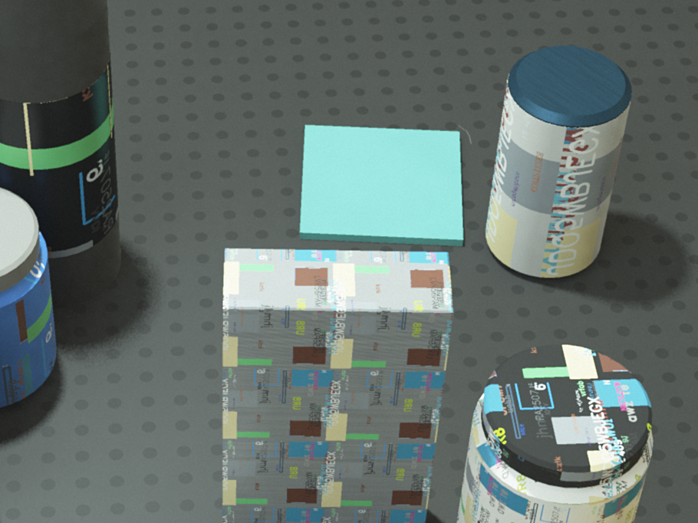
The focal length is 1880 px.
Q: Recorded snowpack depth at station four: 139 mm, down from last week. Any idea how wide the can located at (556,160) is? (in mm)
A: 65
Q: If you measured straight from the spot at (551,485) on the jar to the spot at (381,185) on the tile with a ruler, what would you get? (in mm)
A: 329
